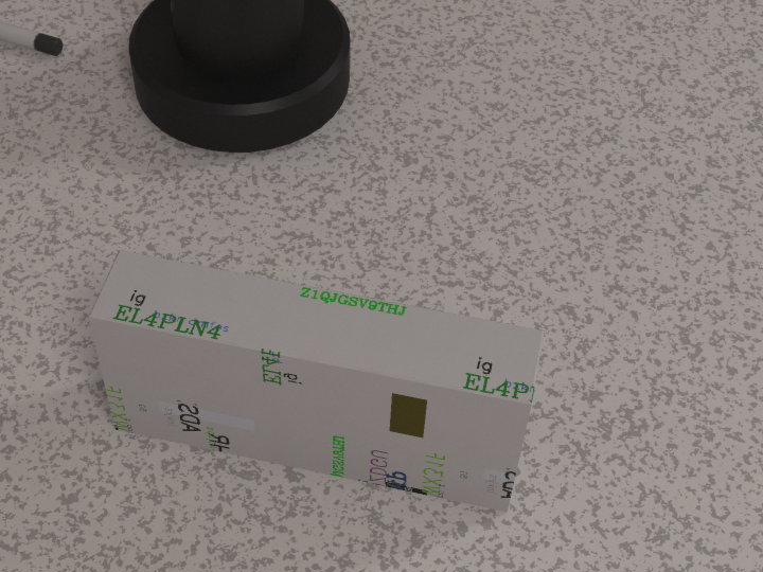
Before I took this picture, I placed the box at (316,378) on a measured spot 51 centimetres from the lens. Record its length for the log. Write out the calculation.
Distance from the camera: about 51.0 cm (given)
Opposite edges: (91, 330), (526, 421)
Size in pixels = sqrt((526 - 91)^2 + (421 - 330)^2) = 444 px
Focal length: about 1270 px
Real size = distance from the camera * size in pixels / focal length = 51.0 * 444 / 1270 = 17.8 cm
